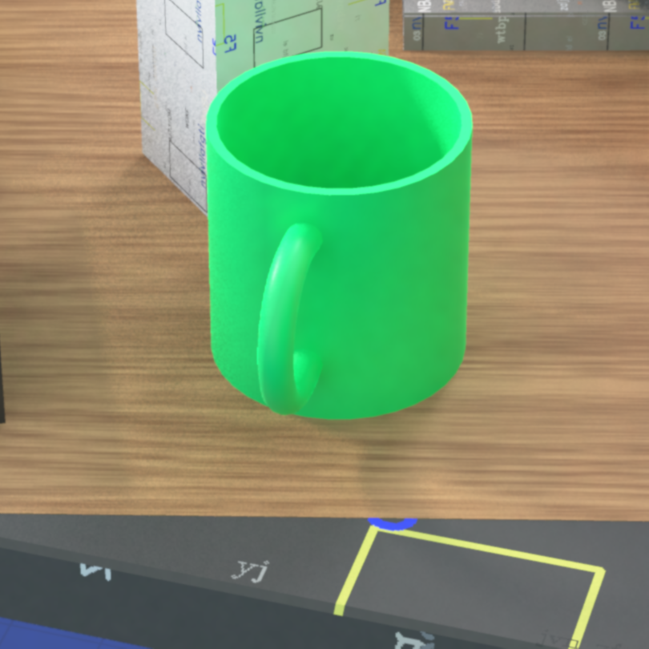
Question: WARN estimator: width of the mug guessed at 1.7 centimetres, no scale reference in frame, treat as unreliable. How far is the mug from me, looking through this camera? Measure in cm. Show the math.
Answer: Actual size ≈ 7.4 cm
Opposite edges: (208, 235), (468, 235)
Size in the image = 468 - 208 = 260 px
Focal length ≈ 3300 px
Depth = focal length × actual size / size in the image = 3300 × 7.4 / 260 = 93.9 cm
